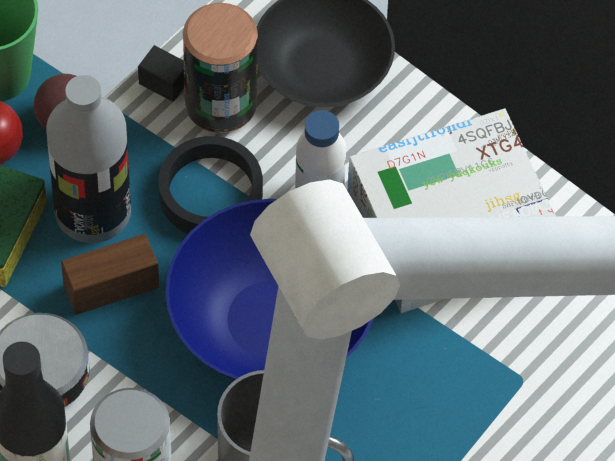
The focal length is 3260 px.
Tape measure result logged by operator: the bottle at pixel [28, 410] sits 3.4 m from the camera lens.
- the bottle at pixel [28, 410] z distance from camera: 3.4 m
